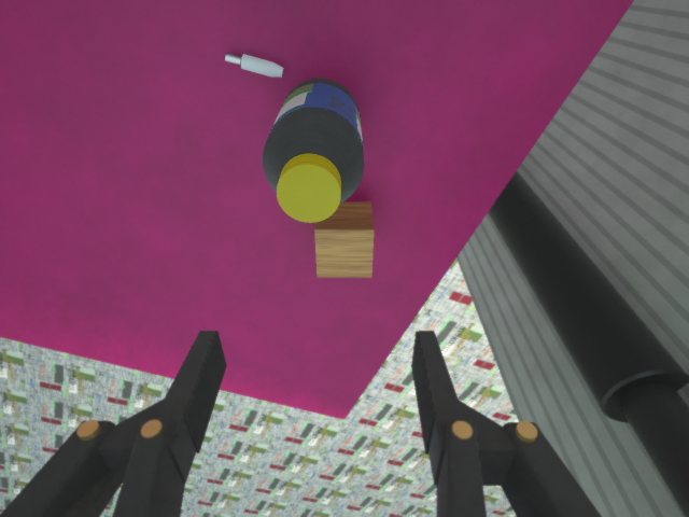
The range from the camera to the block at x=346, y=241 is 29.3 cm.
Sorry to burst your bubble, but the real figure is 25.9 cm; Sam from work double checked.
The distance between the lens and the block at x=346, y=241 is 25.9 cm.
